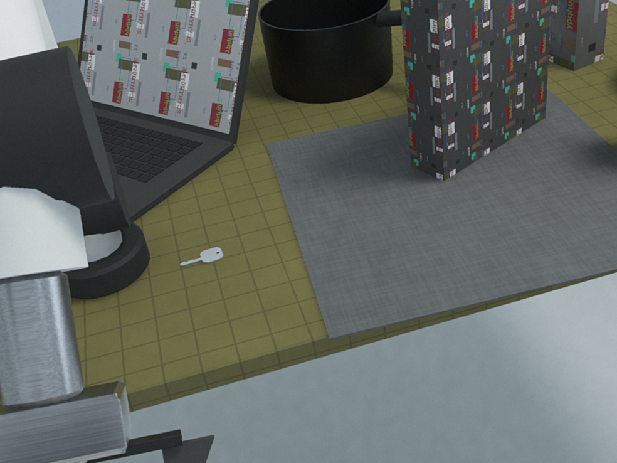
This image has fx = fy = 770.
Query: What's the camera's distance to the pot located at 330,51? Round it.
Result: 110 centimetres
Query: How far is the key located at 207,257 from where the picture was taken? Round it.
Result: 87 centimetres
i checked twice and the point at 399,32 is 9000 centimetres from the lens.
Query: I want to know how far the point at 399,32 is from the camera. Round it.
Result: I think there's been a mix-up: it looks like 134 centimetres, not 9000 centimetres.
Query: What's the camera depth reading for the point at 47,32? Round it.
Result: 72 centimetres
